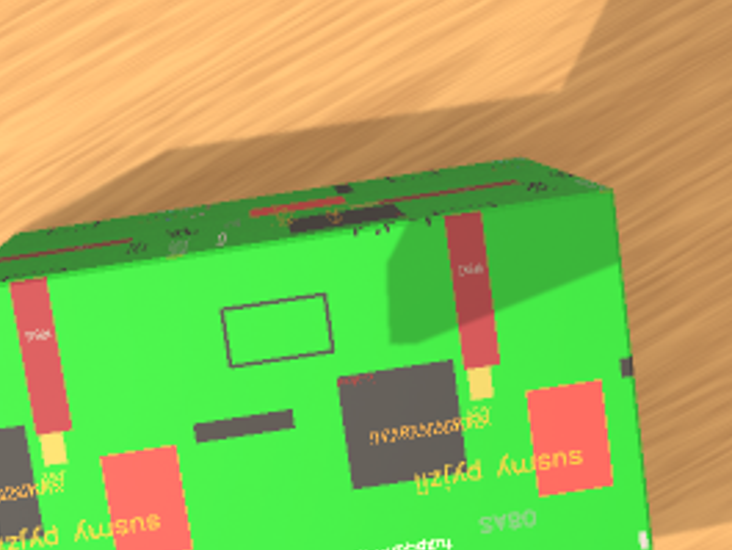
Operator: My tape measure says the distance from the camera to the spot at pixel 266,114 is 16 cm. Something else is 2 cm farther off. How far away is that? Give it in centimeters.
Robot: That would be 18 cm.
